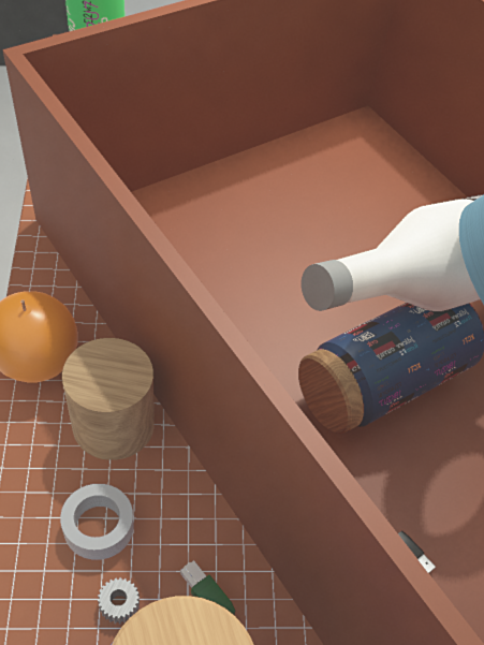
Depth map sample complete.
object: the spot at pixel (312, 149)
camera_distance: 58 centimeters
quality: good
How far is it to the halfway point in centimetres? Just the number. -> 29
